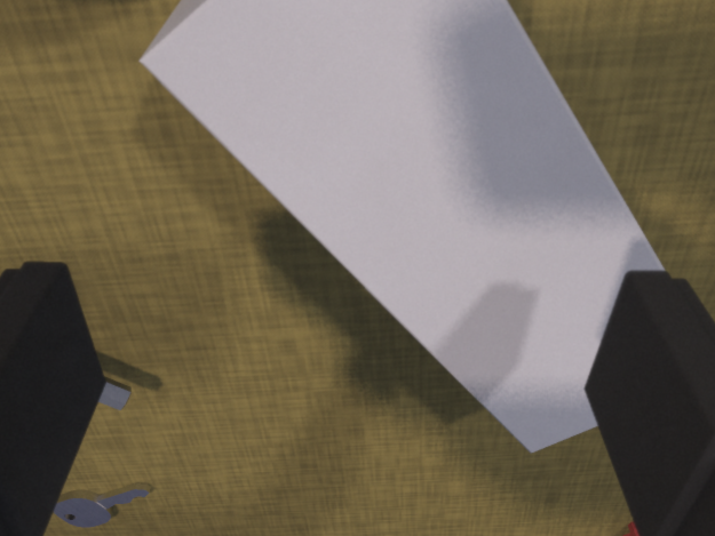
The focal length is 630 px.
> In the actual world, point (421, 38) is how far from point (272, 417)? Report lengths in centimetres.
Roughly 13.8 cm.
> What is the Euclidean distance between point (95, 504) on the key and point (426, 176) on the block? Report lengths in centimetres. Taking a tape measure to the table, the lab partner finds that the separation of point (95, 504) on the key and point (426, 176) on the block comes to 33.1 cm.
I get 33.1 cm.
